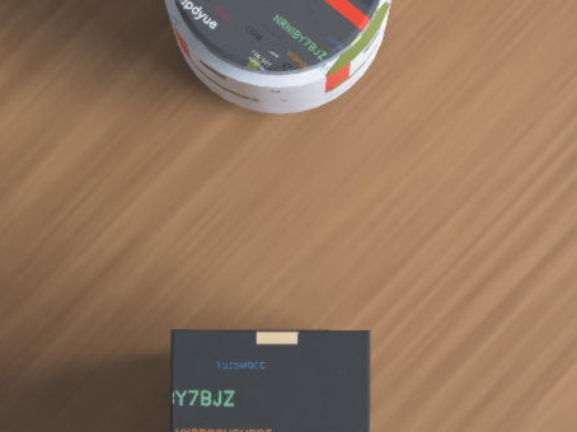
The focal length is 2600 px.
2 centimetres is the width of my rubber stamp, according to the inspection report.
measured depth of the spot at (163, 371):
104 centimetres.
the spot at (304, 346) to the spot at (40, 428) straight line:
23 centimetres.
